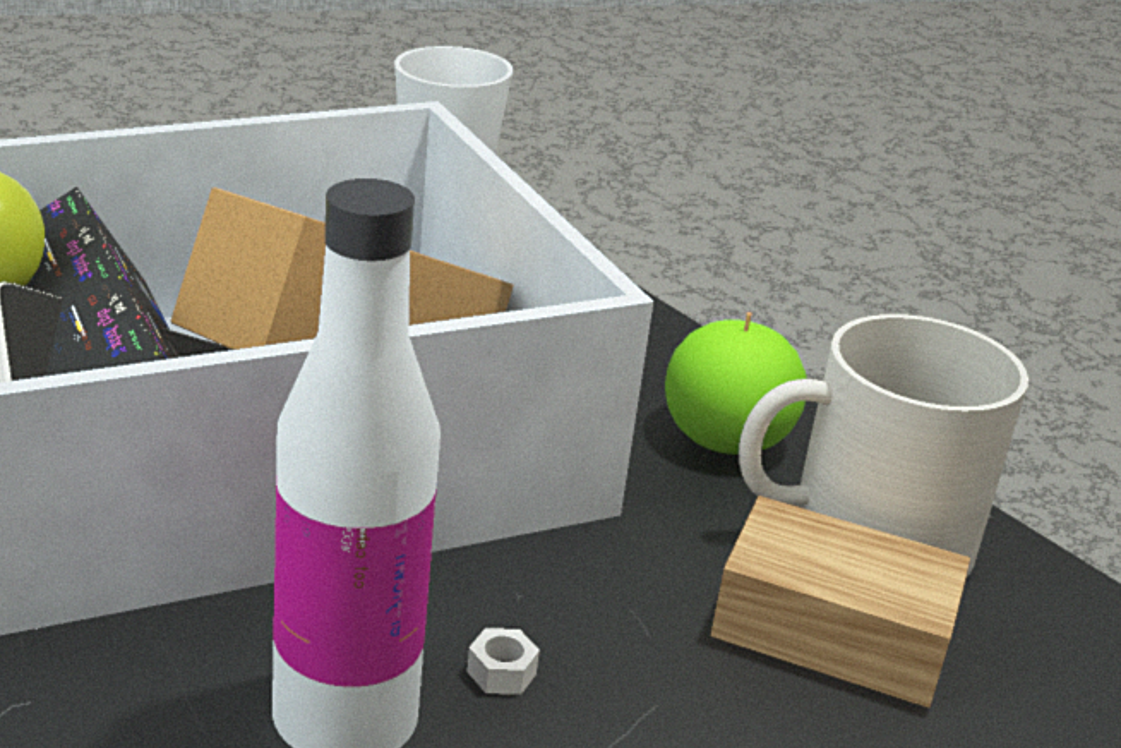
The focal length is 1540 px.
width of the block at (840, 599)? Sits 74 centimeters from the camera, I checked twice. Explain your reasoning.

Distance ~ 74.0 cm (as stated)
Opposite edges: (725, 565), (950, 632)
Size in the image = sqrt((950 - 725)**2 + (632 - 565)**2) = 235 px
Real size = distance * size in the image / focal length = 74.0 * 235 / 1540 = 11.3 cm
